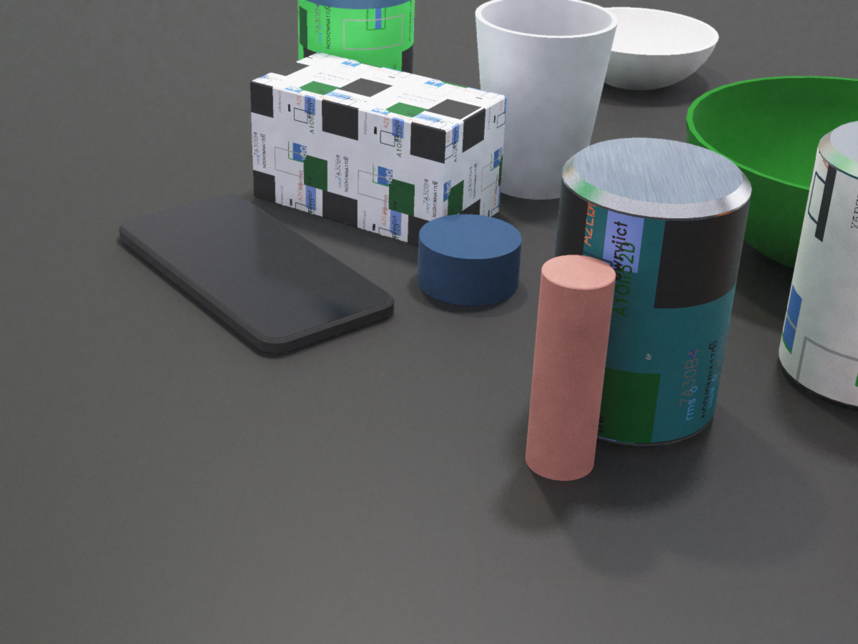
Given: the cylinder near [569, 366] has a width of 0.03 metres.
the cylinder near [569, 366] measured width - 0.03 metres.
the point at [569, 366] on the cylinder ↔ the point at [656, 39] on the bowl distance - 0.61 metres.
